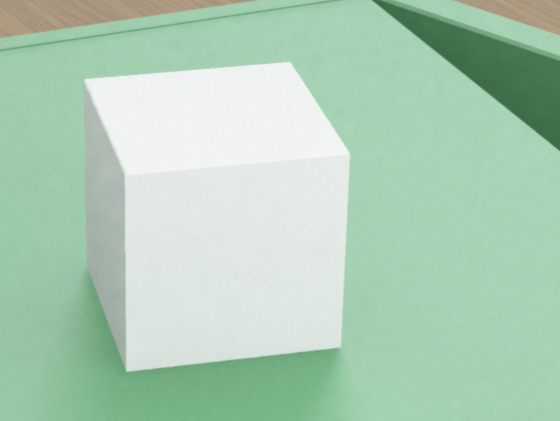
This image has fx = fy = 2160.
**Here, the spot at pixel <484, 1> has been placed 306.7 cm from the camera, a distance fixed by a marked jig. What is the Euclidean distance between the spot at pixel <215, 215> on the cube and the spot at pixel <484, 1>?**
Between the spot at pixel <215, 215> on the cube and the spot at pixel <484, 1>, the distance is 265.8 cm.

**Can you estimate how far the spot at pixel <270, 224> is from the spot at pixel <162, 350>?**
Going straight from the spot at pixel <162, 350> to the spot at pixel <270, 224> covers 3.6 cm.

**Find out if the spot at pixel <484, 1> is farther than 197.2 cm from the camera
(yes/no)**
Yes.

